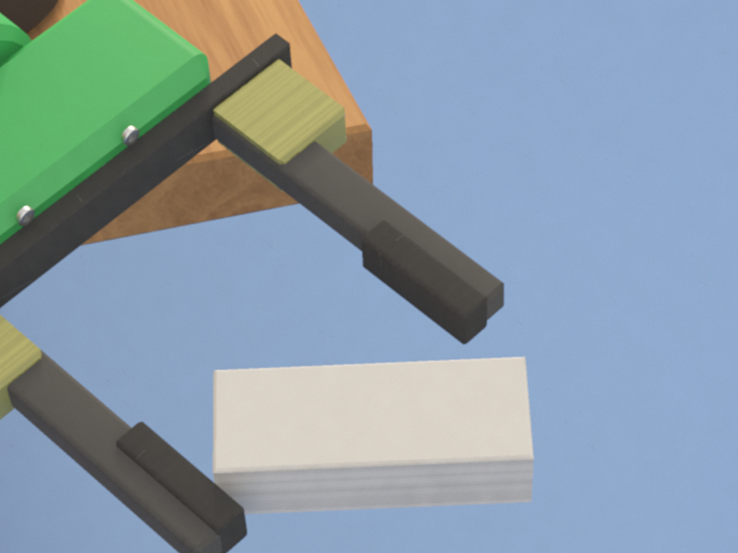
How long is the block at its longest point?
71 millimetres
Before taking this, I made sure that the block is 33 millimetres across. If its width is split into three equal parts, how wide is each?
11 millimetres
